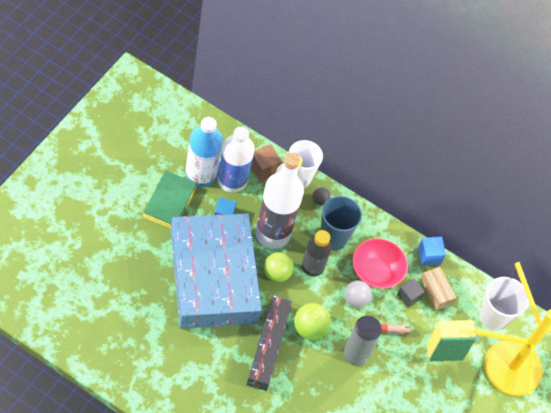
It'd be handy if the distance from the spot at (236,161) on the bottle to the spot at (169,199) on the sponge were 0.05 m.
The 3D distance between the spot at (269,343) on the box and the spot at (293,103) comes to 0.94 m.
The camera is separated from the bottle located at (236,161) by 2.66 m.
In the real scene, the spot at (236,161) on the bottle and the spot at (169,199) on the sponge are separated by 0.17 m, point to point.
